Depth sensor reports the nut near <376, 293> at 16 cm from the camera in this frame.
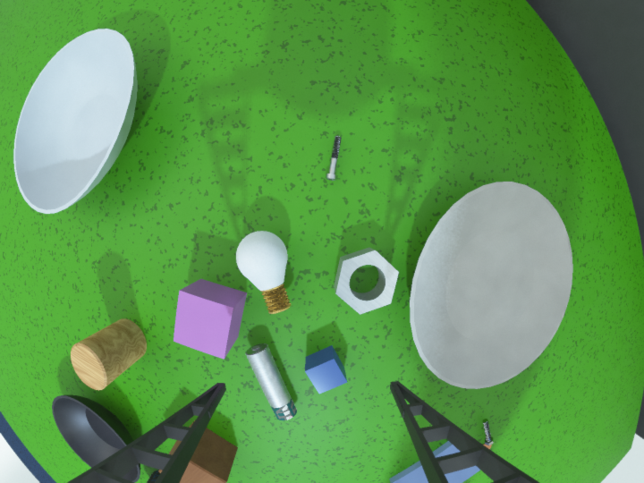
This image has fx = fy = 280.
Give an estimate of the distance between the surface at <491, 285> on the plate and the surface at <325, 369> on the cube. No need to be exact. about 12 cm
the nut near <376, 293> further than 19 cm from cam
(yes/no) no
